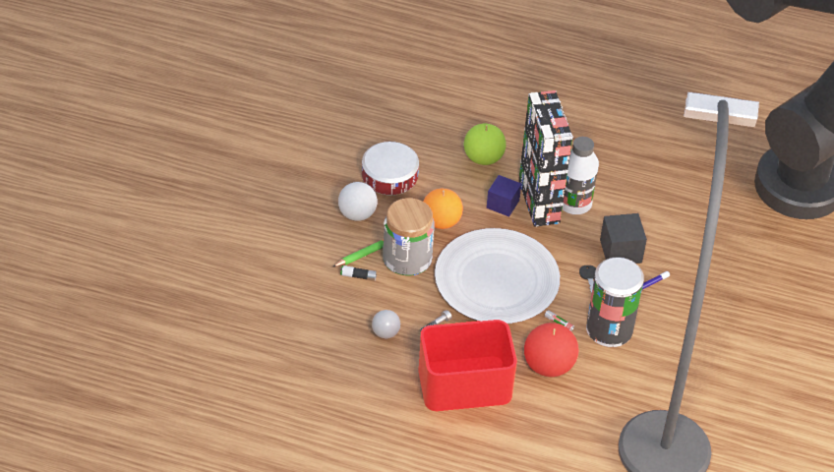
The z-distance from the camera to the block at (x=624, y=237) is 2.6 metres.
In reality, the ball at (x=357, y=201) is 0.05 metres wide.
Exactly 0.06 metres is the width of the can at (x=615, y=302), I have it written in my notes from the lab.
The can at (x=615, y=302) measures 0.06 metres across.
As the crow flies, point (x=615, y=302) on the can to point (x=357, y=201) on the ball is 0.4 metres.
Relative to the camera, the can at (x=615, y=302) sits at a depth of 2.36 metres.
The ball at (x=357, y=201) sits 2.52 metres from the camera.
